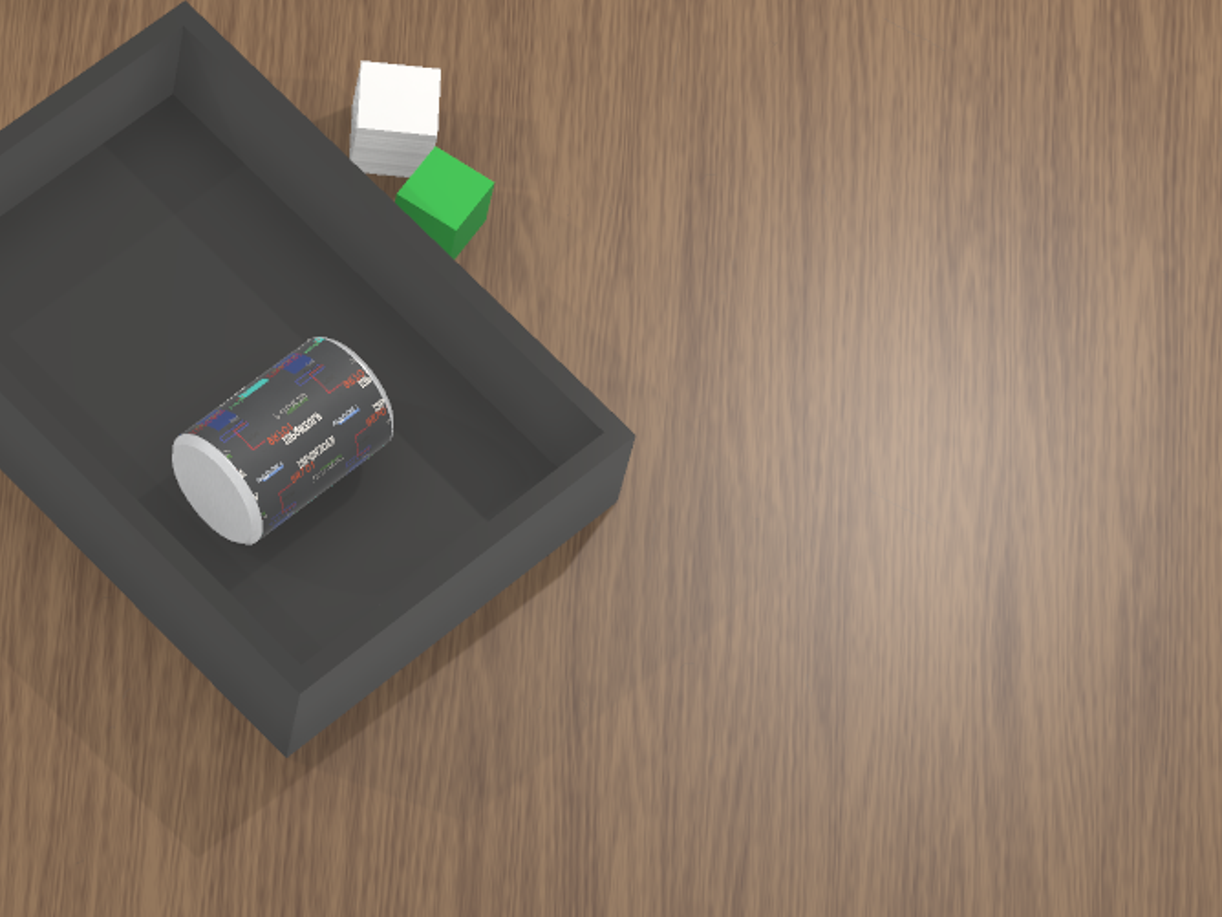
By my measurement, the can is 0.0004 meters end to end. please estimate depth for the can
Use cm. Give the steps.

0.0004 meters can't be right, so I'll go by the picture.
True size ≈ 12.5 cm
Edges: (194, 506), (372, 373)
Size in pixels = √((372 - 194)² + (506 - 373)²) = 222 px
Focal length ≈ 7050 px
Distance = focal length · true size / size in pixels = 7050 · 12.5 / 222 = 397.0 cm
